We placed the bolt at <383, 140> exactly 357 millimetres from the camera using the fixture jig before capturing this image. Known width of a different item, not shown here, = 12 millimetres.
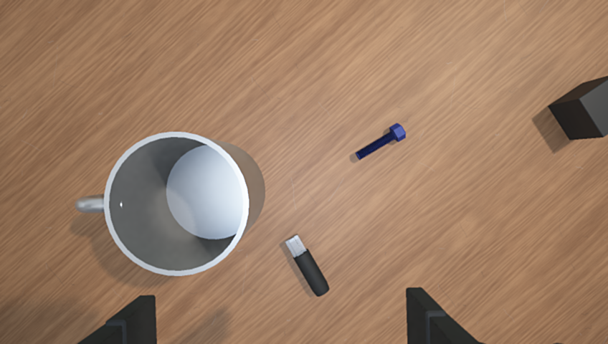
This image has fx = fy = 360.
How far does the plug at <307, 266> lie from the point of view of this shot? 354 millimetres
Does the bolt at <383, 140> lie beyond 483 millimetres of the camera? no
